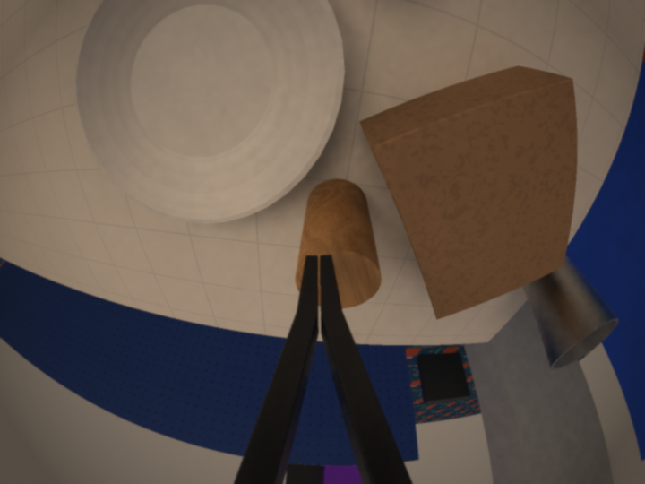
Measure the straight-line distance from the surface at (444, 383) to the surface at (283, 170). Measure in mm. 1991mm
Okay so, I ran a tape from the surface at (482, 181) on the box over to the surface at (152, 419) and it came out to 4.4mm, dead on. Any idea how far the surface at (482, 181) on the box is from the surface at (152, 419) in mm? I think there's been a mix-up: it looks like 648mm, not 4.4mm.
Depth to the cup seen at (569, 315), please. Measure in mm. 122mm
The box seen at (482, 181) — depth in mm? 102mm
